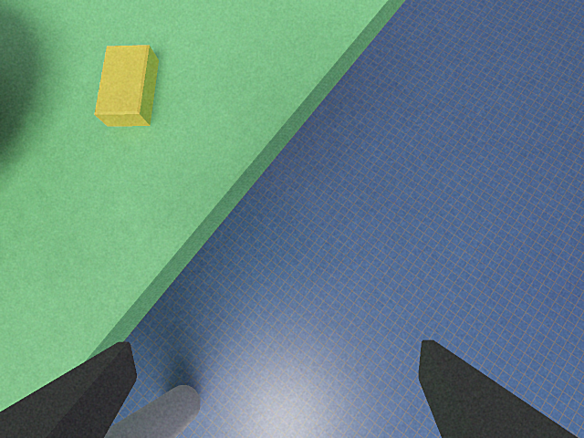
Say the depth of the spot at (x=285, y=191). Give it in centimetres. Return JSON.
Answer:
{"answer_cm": 95.3}
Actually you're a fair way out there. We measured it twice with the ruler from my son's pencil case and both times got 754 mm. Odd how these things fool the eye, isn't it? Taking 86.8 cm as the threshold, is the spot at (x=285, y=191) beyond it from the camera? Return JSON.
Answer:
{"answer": false}
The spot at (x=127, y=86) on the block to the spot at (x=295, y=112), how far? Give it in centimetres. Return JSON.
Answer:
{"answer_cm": 8.1}
